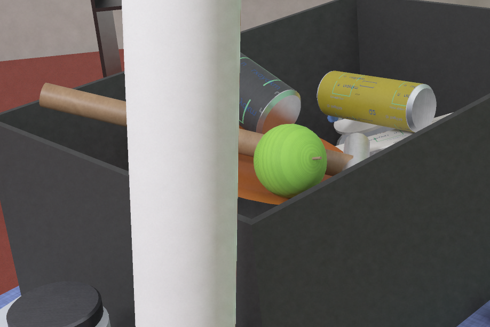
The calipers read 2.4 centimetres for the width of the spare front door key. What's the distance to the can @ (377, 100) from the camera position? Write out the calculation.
Real span ≈ 5.2 cm
Edges: (372, 124), (379, 77)
Apparent span = √((379 − 372)² + (124 − 77)²) = 48 px
Focal length ≈ 870 px
Distance from the camera = focal length × real span ÷ apparent span = 870 × 5.2 ÷ 48 = 94.2 cm
